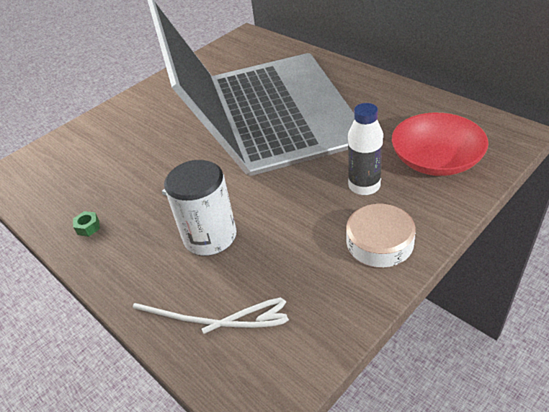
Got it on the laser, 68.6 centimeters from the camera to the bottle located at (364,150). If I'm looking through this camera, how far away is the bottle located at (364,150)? 68.6 centimeters
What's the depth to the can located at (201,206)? 62.5 centimeters
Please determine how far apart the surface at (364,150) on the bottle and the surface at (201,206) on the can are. 22.8 centimeters
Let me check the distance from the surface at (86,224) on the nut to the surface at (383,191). 42.4 centimeters
